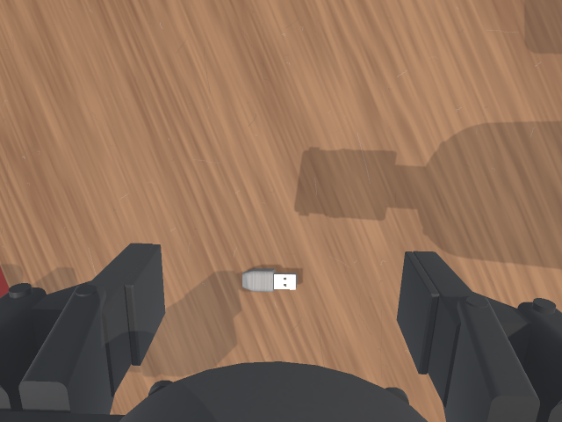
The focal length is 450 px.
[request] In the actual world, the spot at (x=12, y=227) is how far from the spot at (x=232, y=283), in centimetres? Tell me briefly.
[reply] Around 13.8 cm, point to point.
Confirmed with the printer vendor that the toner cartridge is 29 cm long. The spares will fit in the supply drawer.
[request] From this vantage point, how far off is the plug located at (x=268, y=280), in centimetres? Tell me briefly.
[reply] Close to 24.2 cm.
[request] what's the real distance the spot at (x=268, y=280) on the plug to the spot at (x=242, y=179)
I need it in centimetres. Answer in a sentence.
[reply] They're about 5.7 cm apart.
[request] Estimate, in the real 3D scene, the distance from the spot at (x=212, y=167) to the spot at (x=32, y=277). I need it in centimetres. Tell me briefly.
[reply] Just about 12.9 cm.
